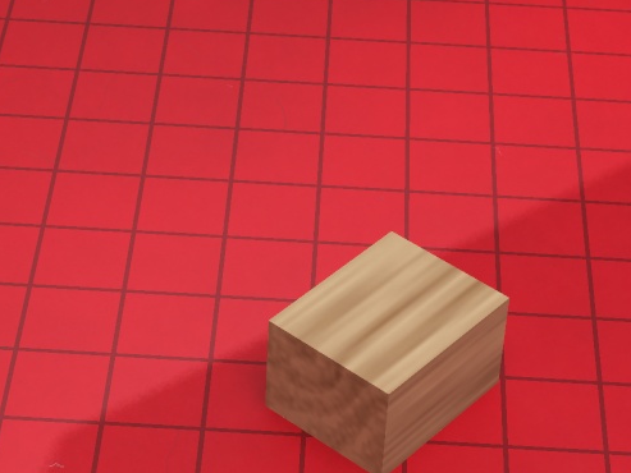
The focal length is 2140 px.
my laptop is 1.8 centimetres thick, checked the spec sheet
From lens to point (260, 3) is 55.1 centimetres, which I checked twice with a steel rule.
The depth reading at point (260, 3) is 55.1 centimetres.
